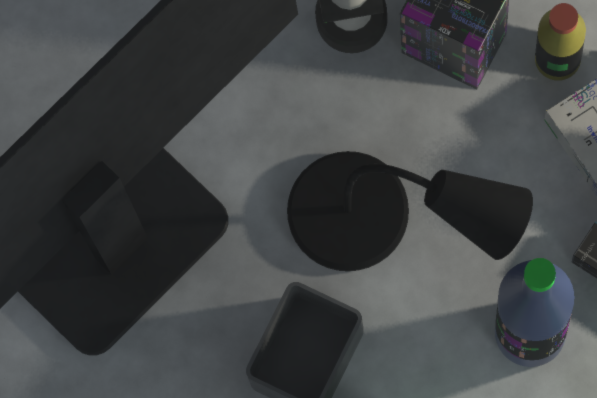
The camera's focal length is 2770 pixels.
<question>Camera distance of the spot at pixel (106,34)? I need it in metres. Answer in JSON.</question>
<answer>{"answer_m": 3.05}</answer>
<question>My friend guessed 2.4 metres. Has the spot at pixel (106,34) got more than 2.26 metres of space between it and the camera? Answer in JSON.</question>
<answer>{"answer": true}</answer>
